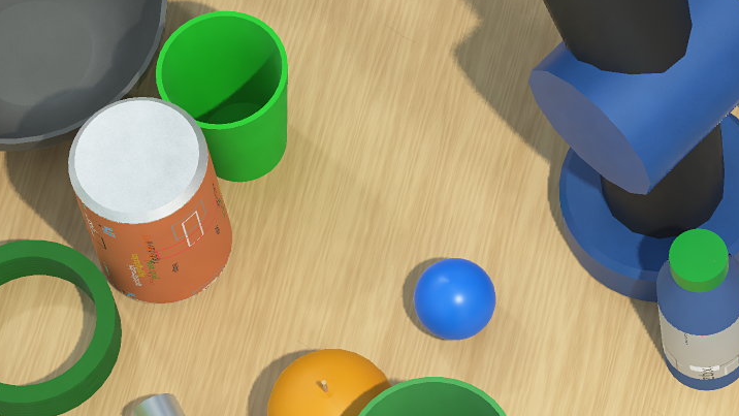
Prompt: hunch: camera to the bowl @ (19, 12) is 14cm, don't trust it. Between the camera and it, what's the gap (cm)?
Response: 268cm.

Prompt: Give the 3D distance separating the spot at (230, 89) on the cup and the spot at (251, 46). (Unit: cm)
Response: 5cm.

